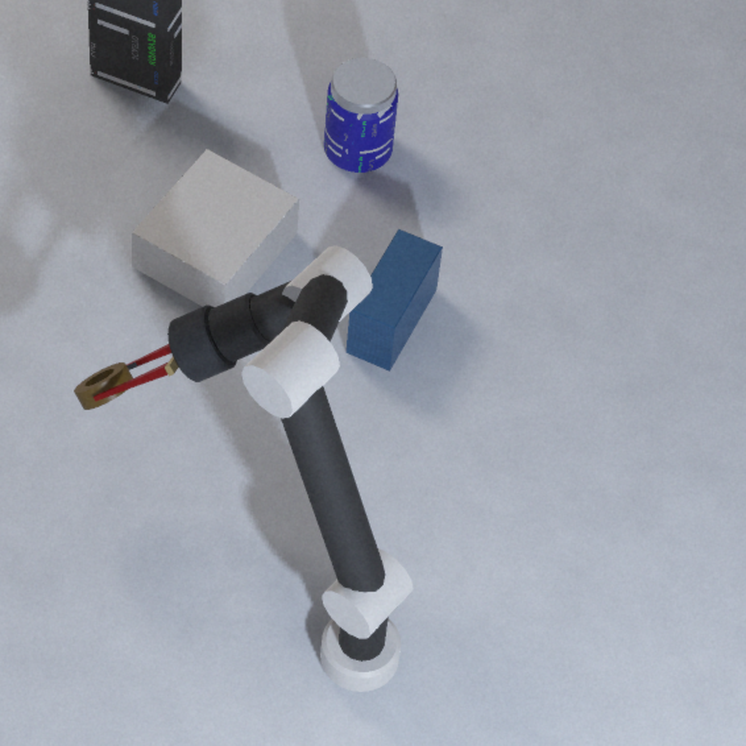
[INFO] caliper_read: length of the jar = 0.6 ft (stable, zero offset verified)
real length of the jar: 0.6 ft
